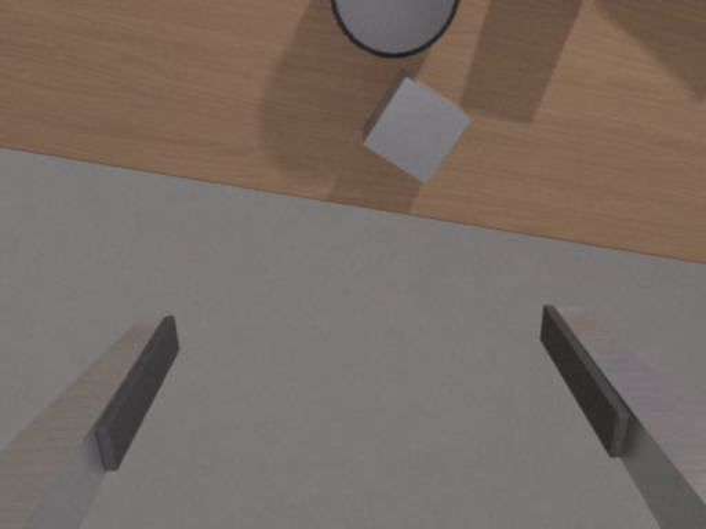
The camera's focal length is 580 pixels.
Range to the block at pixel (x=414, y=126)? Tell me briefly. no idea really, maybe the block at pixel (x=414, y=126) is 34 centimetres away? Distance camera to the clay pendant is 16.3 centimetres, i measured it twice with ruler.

Somewhere near 38.6 centimetres.

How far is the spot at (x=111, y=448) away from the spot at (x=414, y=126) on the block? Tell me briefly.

About 32.4 centimetres apart.

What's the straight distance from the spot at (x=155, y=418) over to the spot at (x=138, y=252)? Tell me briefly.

About 49.9 centimetres.

